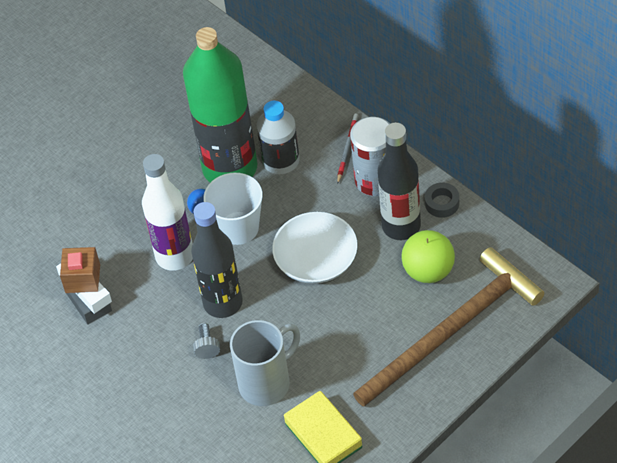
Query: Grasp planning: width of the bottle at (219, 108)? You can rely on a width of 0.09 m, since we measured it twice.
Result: 0.09 m
